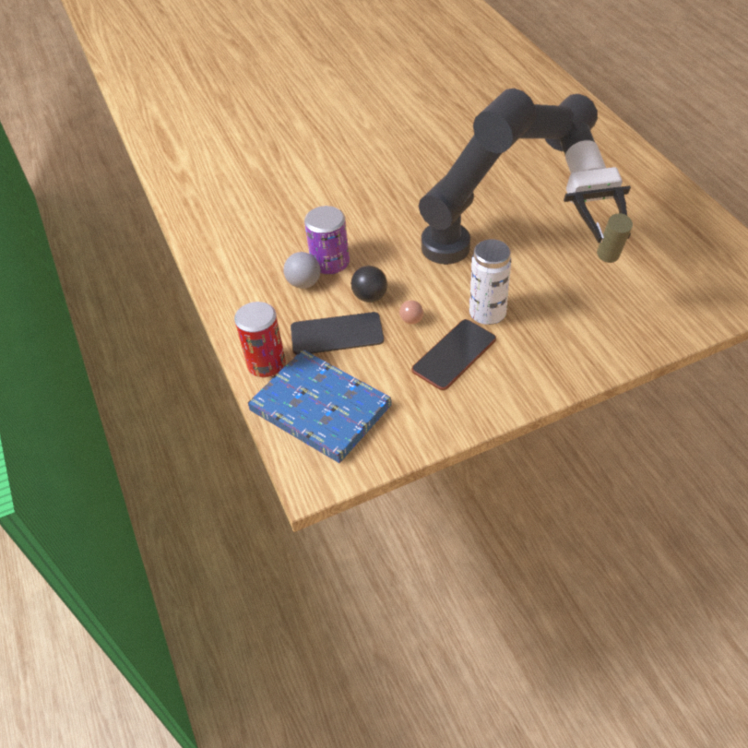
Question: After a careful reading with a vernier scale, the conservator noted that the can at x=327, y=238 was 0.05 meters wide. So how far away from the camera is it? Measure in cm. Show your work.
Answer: Physical size = 5.0 cm (from the question)
Opposite edges: (307, 242), (347, 238)
Size in the image = sqrt((347 - 307)**2 + (242 - 238)**2) = 40 px
Focal length ~ 810 px
Depth = focal length * physical size / size in the image = 810 * 5.0 / 40 = 101.2 cm
